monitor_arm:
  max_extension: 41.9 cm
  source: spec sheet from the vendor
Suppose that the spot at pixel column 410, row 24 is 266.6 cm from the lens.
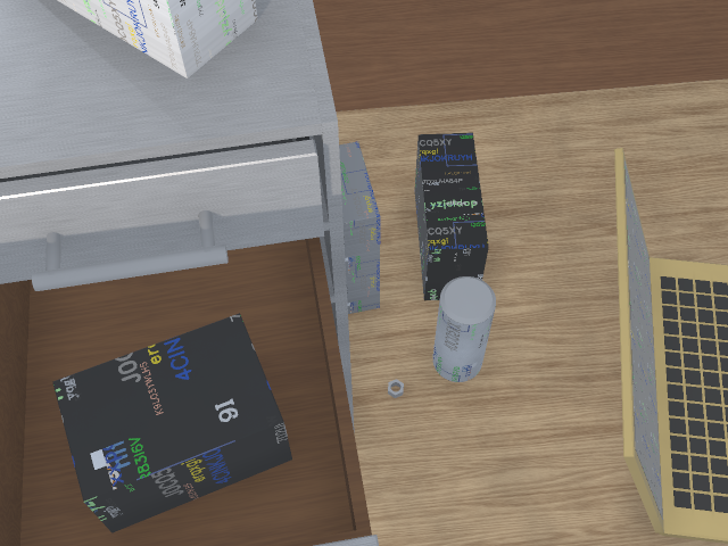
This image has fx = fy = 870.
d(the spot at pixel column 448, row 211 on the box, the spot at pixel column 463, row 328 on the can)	16 cm.
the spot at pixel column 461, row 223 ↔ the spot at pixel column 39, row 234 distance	52.5 cm.
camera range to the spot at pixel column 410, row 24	266.6 cm.
